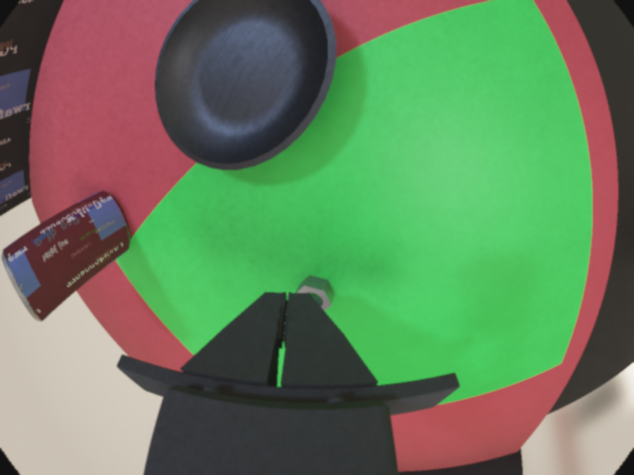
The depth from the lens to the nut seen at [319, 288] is 12.5 cm.
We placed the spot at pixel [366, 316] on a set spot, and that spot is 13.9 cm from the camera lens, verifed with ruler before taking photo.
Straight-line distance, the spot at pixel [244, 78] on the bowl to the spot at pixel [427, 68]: 7.9 cm.
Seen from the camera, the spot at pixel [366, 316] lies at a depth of 13.9 cm.
